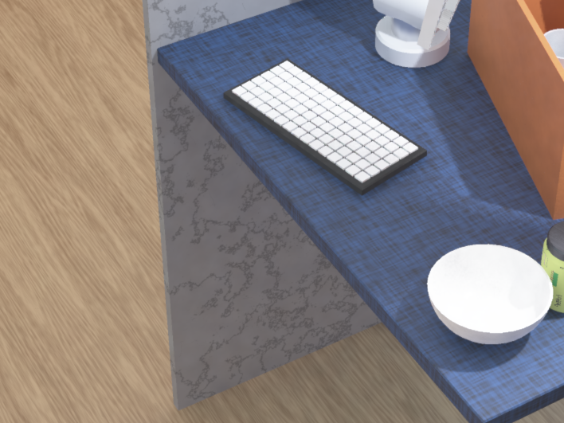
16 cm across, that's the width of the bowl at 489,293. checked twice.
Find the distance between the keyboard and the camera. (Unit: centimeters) The depth is 234 cm.
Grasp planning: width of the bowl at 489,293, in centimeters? According to the information above, 16 cm.
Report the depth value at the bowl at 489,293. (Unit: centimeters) That's 209 cm.
